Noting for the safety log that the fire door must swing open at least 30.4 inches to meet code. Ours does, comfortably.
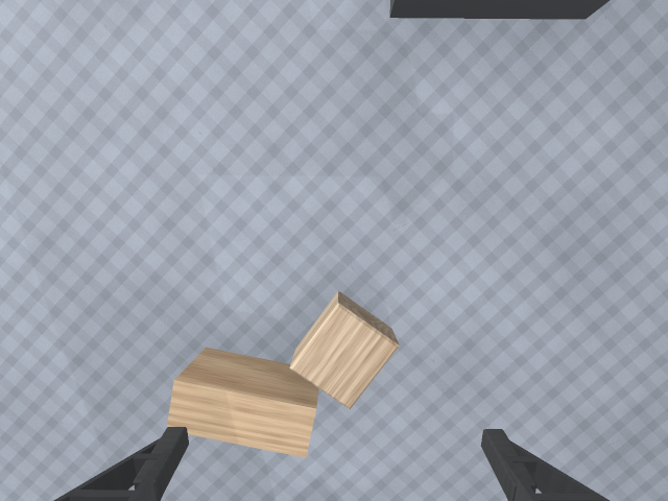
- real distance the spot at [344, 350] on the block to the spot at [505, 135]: 5.7 inches.
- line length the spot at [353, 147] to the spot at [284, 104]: 1.8 inches.
